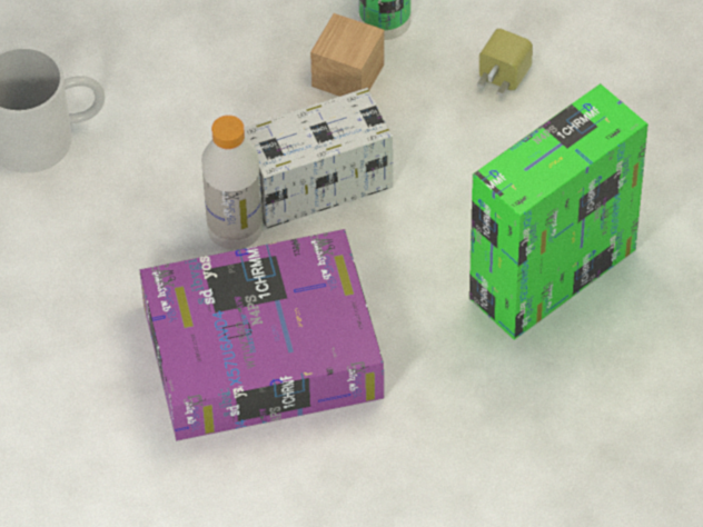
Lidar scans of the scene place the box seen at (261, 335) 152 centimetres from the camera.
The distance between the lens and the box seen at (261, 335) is 152 centimetres.
